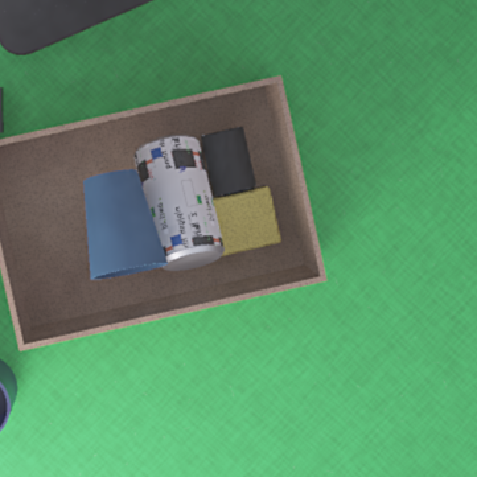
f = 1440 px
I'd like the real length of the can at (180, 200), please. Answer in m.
0.13
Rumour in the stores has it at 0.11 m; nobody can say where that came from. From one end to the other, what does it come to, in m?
0.13
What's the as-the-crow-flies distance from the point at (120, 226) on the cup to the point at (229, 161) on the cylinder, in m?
0.16
